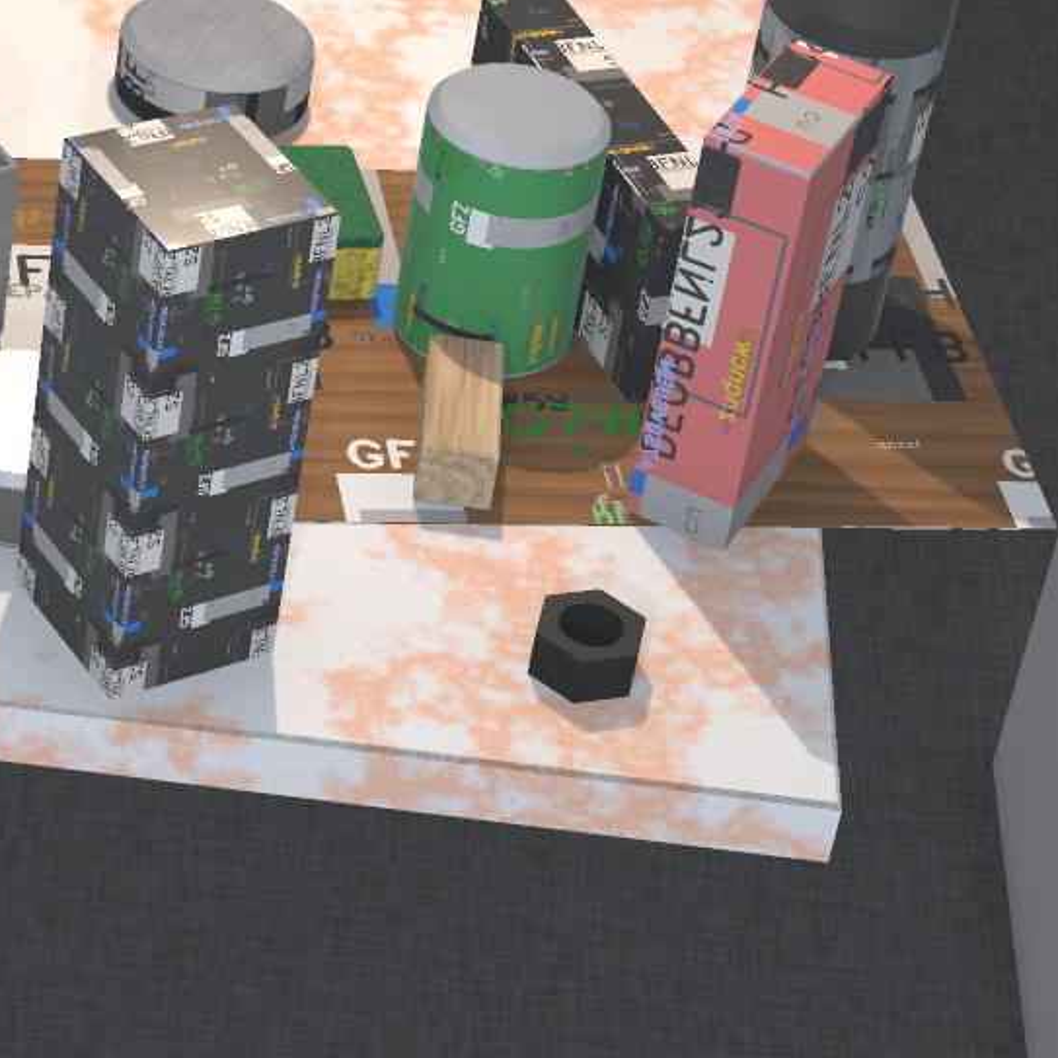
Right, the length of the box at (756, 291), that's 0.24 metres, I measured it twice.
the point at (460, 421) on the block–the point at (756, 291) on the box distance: 0.17 metres
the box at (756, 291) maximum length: 0.24 metres
